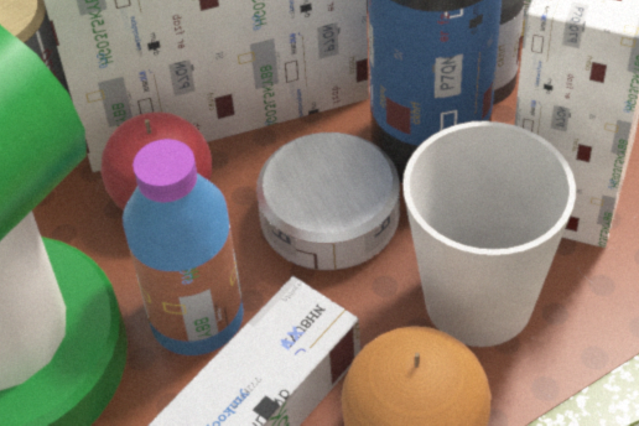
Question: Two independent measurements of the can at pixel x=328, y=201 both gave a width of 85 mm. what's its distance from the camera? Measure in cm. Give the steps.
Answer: Physical size = 8.5 cm, as given
Endpoints: (258, 201), (398, 201)
Apparent size = 398 - 258 = 140 px
Focal length ≈ 1240 px
Depth = focal length · physical size / apparent size = 1240 · 8.5 / 140 = 75.3 cm
